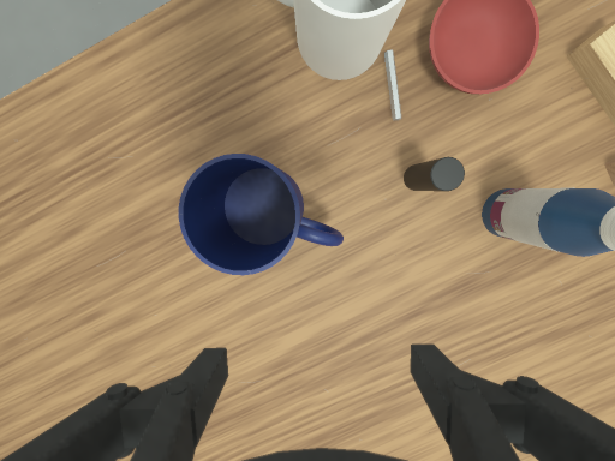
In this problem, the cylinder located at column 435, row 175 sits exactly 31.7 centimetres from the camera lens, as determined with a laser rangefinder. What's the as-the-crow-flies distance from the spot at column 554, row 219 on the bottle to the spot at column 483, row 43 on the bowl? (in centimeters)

I get 23.5 centimetres.

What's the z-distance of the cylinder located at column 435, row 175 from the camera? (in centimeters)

I'll go with the given 31.7 centimetres.

